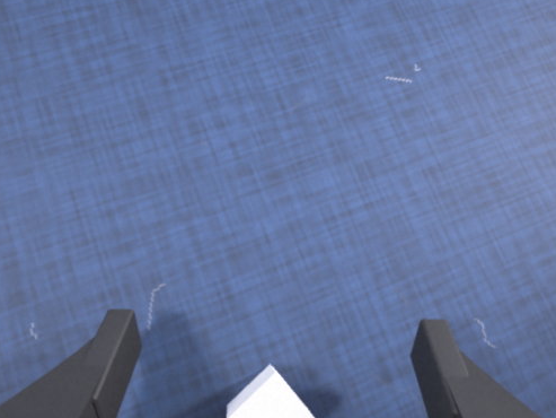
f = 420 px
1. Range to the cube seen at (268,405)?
108 mm
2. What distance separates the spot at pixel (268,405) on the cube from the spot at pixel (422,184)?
87 mm
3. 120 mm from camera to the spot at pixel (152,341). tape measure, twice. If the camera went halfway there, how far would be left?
60 mm
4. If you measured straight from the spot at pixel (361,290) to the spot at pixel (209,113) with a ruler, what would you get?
75 mm
